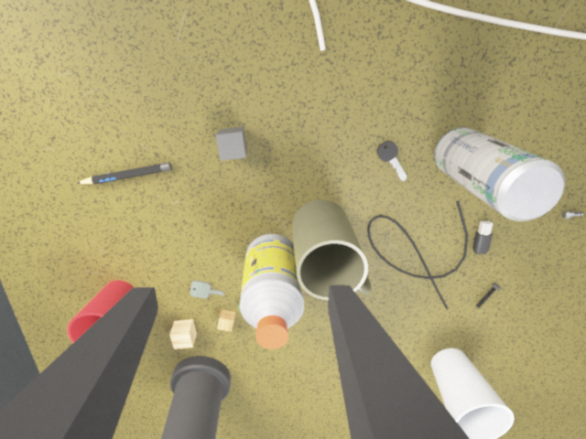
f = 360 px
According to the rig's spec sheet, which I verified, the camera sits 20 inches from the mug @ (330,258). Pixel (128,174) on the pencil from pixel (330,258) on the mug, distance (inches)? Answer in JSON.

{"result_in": 12}

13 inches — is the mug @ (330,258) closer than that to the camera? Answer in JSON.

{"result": false}

